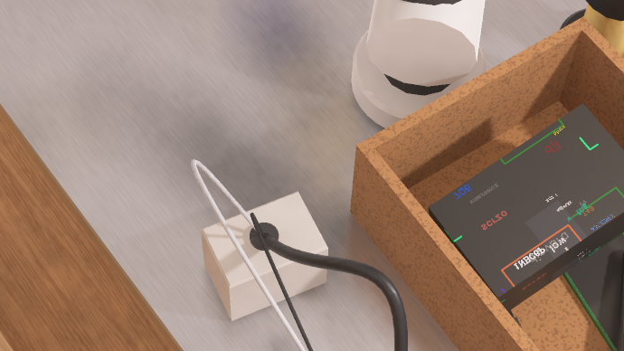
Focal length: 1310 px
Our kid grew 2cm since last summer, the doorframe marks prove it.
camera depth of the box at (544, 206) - 115cm
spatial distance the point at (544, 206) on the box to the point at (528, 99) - 17cm
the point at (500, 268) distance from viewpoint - 114cm
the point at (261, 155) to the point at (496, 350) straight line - 32cm
